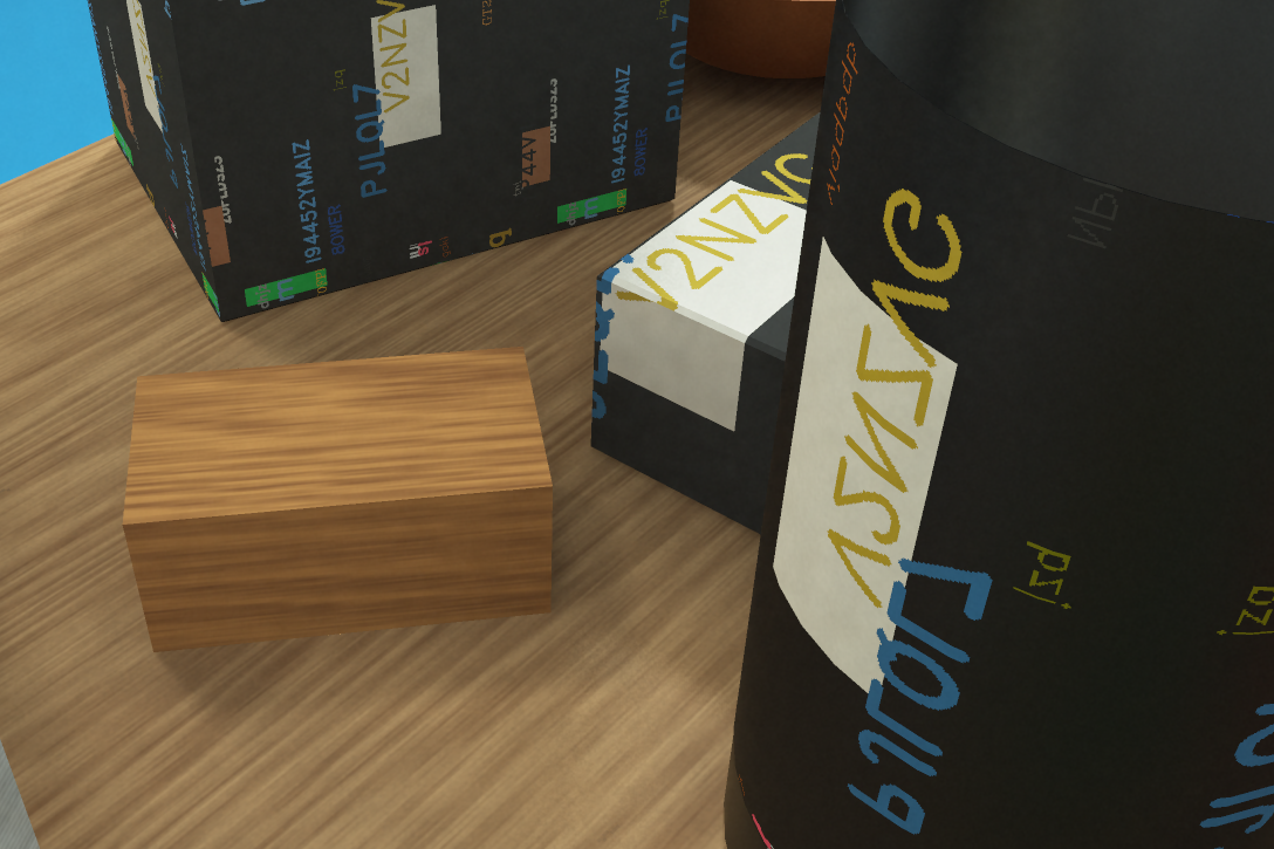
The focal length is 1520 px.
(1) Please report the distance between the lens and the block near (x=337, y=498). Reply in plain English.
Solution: The depth is 7.9 inches.
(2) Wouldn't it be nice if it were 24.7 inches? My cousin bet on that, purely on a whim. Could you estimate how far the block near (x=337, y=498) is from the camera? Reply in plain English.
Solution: Estimated at 7.9 inches.
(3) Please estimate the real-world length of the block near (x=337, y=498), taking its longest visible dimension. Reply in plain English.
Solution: around 2.2 inches
